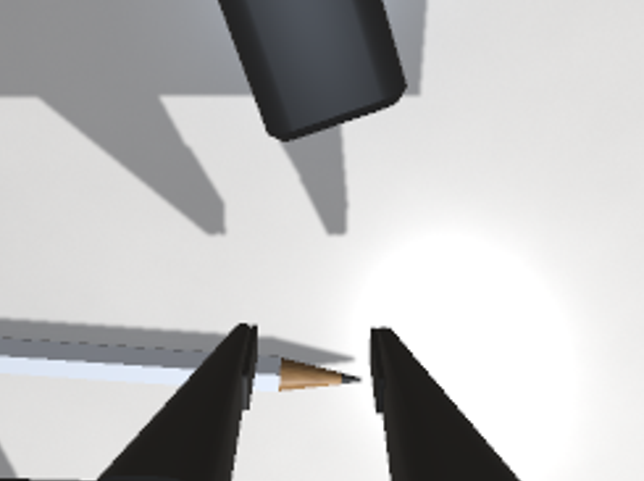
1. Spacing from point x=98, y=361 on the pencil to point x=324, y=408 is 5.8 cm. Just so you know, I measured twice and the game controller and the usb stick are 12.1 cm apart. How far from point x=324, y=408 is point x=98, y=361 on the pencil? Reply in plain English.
Straight-line distance, point x=98, y=361 on the pencil to point x=324, y=408: 5.8 cm.
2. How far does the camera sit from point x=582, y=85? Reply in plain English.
Relative to the camera, point x=582, y=85 sits at a depth of 14.3 cm.
